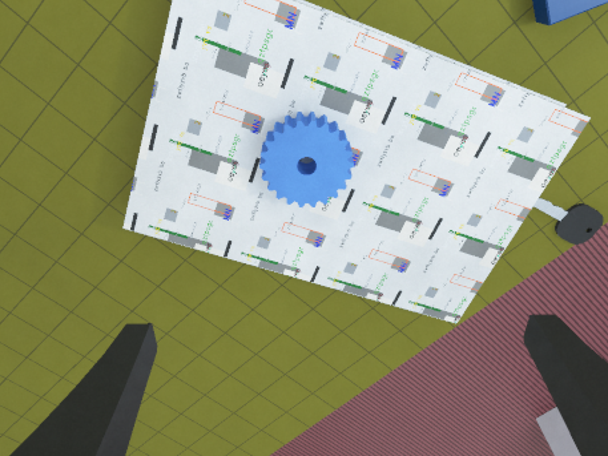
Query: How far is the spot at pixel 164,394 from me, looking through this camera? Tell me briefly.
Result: It's about 40.9 centimeters away.
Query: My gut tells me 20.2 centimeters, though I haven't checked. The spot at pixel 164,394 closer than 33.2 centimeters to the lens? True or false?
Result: False.
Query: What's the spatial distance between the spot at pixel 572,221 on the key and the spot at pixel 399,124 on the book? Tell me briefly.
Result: Roughly 15.4 centimeters in a straight line.
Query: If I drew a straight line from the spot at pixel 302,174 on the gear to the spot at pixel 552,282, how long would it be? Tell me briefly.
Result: Around 108.8 centimeters.
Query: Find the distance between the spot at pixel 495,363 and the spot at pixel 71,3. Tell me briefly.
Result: ~130.4 centimeters
